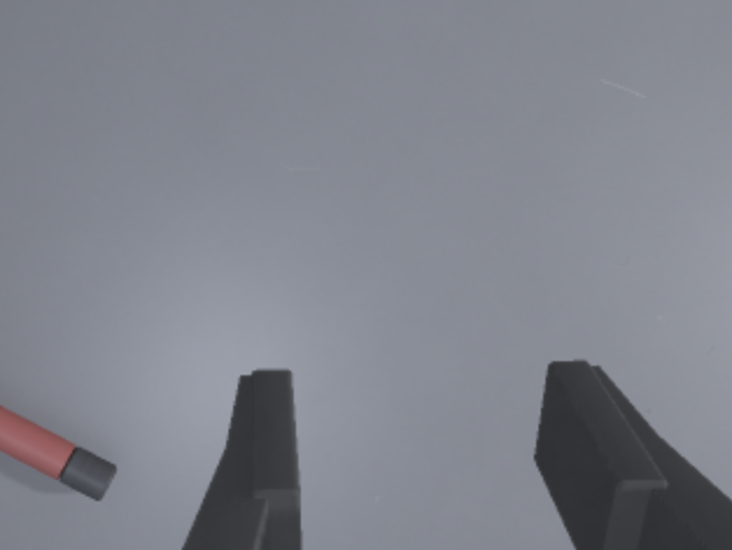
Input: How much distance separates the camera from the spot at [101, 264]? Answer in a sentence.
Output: It's 0.221 meters away.
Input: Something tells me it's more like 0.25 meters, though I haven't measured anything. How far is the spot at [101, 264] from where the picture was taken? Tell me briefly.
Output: About 0.221 meters.
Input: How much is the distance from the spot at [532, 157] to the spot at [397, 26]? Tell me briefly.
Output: Straight line: 0.056 meters.
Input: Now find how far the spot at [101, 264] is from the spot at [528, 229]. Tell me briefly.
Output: roughly 0.128 meters
